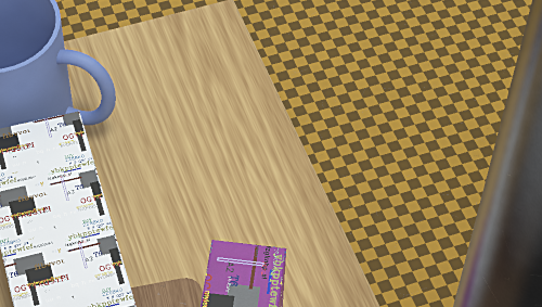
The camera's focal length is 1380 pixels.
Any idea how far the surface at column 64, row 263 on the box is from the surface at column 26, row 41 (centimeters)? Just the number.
20.5
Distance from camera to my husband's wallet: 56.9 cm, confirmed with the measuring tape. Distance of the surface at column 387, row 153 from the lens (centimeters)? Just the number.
212.7
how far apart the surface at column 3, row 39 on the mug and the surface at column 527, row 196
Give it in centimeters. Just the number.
67.9
